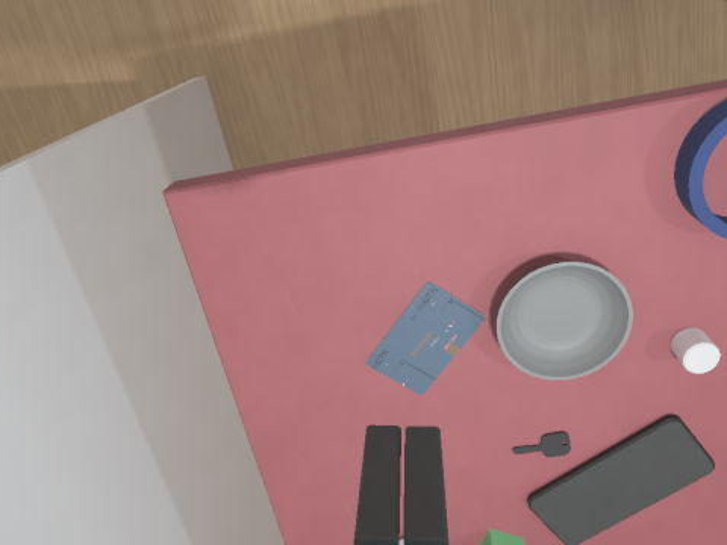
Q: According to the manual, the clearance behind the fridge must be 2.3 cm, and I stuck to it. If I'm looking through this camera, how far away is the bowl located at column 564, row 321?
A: 46.7 cm.
